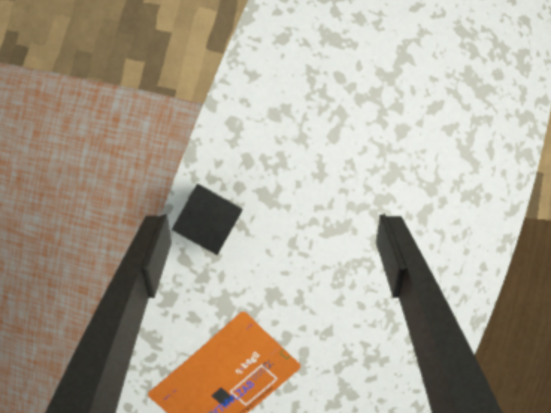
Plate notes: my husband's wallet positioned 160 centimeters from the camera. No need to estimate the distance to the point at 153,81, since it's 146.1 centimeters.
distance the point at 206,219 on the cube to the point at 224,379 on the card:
14.1 centimeters.
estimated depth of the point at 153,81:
146.1 centimeters.
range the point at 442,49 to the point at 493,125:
8.4 centimeters.
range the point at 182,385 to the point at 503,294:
87.9 centimeters.
